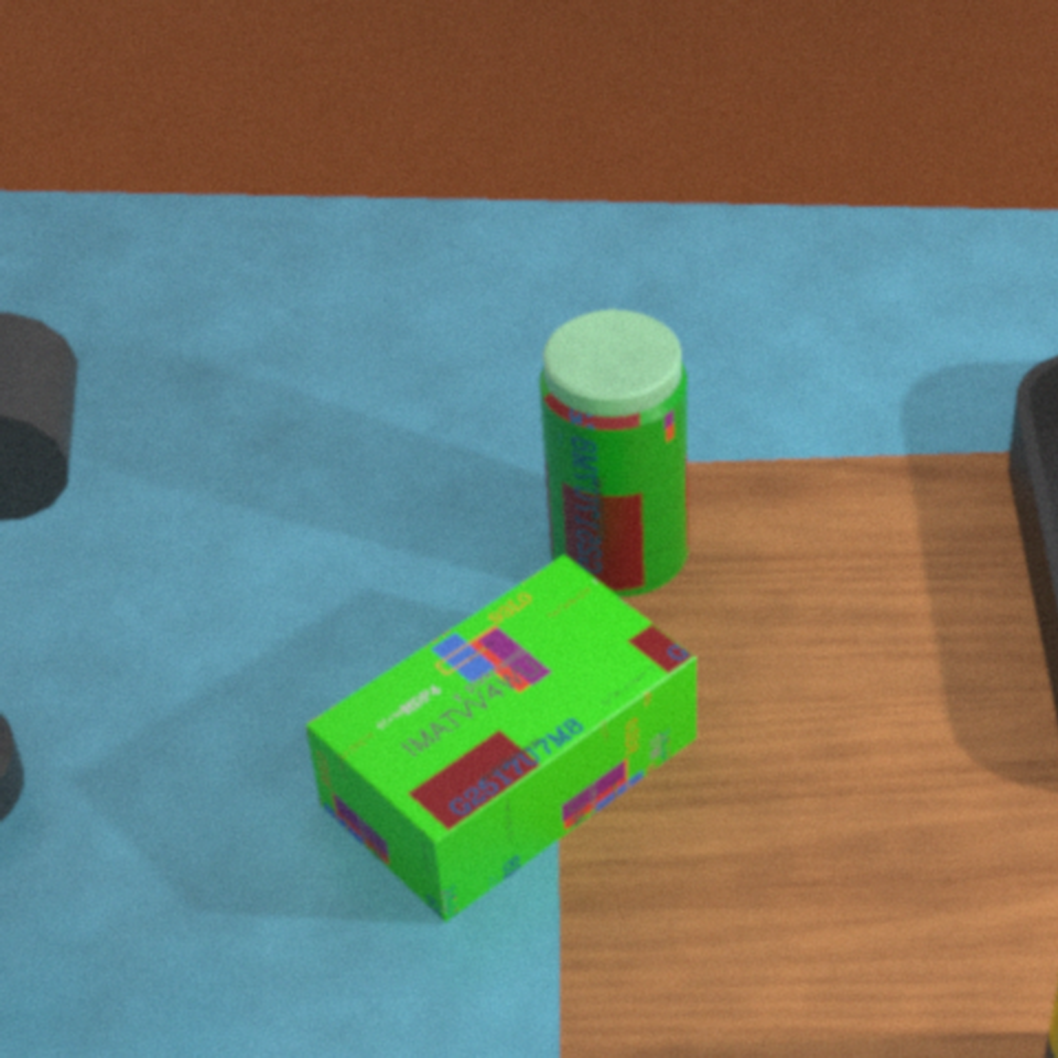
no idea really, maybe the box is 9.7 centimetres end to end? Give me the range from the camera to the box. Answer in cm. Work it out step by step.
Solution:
Physical span ~ 18.7 cm
Endpoints: (355, 838), (650, 621)
Apparent span = sqrt((650 - 355)**2 + (838 - 621)**2) = 366 px
Focal length ~ 2290 px
Depth = focal length * physical span / apparent span = 2290 * 18.7 / 366 = 117.0 cm
